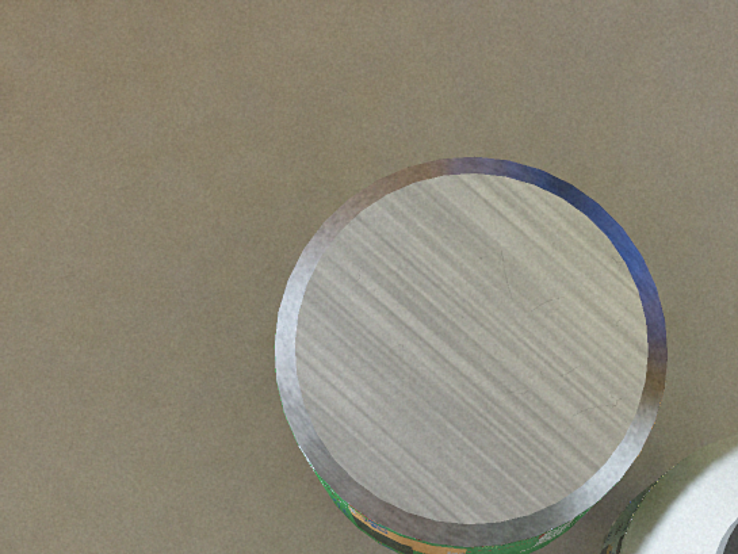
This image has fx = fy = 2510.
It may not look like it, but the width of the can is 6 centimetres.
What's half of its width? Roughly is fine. It works out to 3 centimetres.
